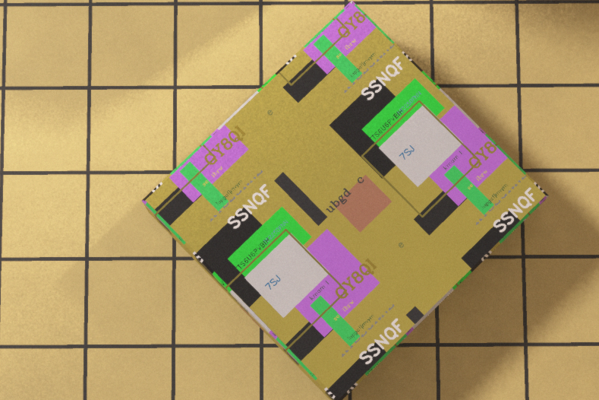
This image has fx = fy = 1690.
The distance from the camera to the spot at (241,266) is 48.4 centimetres.
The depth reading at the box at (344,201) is 48.7 centimetres.
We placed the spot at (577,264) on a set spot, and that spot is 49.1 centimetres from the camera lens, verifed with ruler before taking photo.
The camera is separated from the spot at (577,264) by 49.1 centimetres.
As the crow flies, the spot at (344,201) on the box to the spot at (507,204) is 4.5 centimetres.
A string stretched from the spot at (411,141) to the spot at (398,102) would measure 1.2 centimetres.
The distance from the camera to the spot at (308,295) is 46.3 centimetres.
